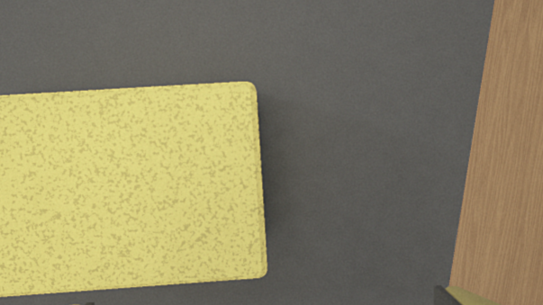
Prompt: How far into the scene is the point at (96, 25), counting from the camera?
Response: 15 centimeters

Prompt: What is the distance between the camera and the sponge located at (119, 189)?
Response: 11.7 centimeters

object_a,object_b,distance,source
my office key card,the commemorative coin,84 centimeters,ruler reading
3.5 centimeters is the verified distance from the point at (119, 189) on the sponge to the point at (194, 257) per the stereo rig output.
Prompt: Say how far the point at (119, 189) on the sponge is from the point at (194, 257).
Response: 3.5 centimeters

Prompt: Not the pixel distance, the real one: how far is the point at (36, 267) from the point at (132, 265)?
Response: 3.3 centimeters

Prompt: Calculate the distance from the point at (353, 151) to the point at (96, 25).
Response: 12.8 centimeters

